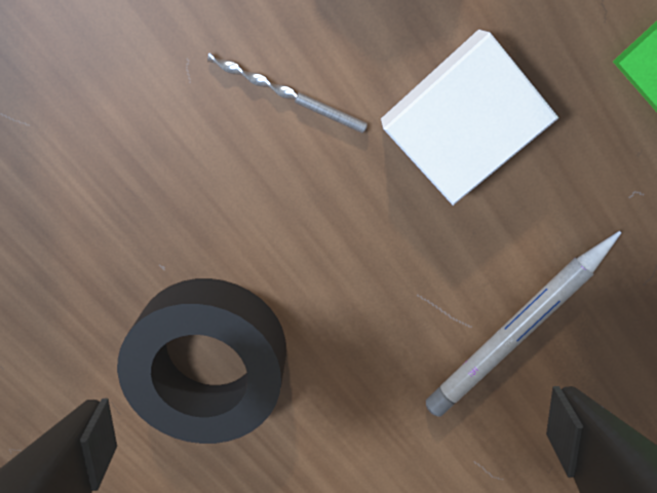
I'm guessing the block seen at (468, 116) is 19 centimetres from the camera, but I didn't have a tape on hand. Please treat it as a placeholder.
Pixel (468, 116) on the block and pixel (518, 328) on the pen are 7.6 centimetres apart.
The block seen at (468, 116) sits 17.2 centimetres from the camera.
